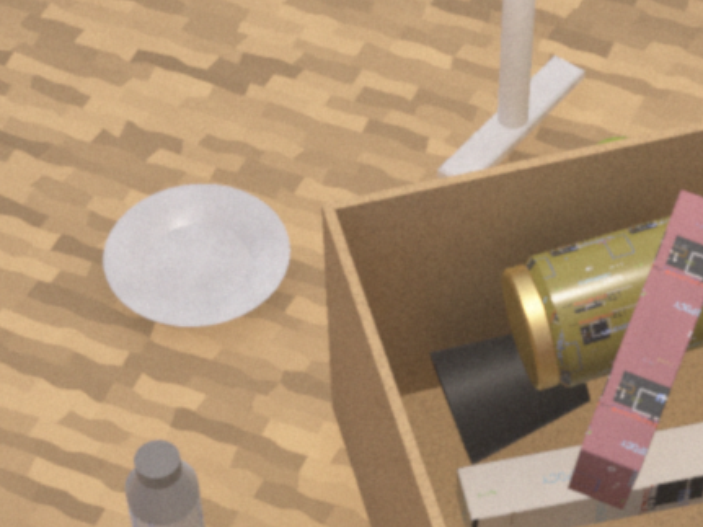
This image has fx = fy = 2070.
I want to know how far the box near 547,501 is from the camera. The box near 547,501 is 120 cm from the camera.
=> 120 cm
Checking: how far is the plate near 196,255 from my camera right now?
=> About 137 cm
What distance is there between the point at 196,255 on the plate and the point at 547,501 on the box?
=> About 31 cm
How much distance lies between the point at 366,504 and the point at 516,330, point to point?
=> About 15 cm
